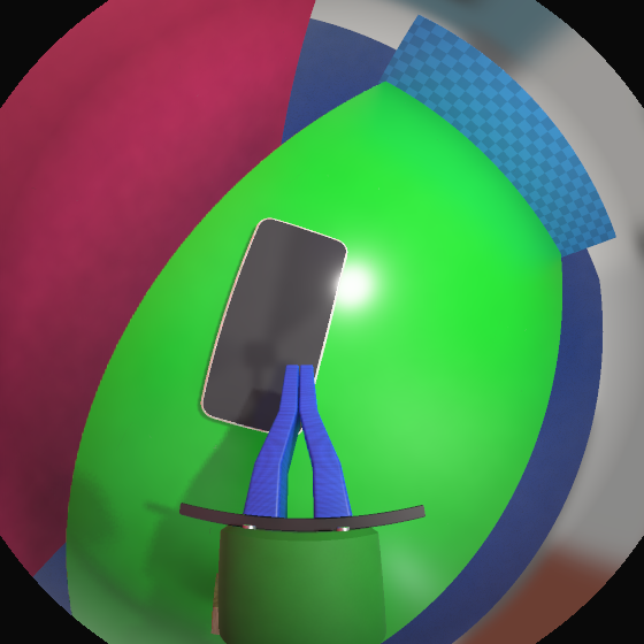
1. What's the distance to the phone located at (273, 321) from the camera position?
17cm.
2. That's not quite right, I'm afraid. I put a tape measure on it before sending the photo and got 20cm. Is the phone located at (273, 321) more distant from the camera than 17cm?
Yep.
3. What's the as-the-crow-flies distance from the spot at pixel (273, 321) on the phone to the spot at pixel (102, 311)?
49cm.
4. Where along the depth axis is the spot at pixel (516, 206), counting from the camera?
37cm.
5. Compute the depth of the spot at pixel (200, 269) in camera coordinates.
20cm.
